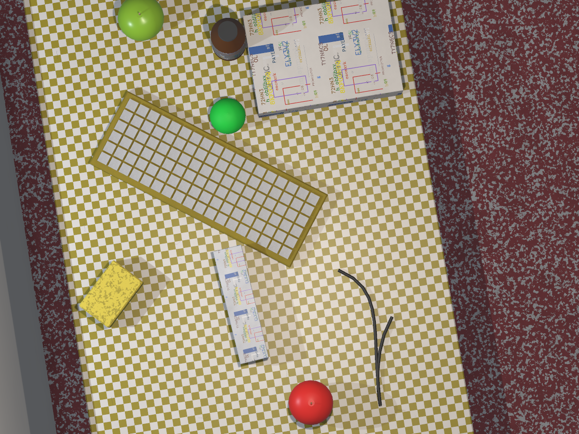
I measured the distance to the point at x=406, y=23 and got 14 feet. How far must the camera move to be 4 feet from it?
10 feet
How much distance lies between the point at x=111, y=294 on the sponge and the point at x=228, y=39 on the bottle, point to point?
roughly 1.4 feet
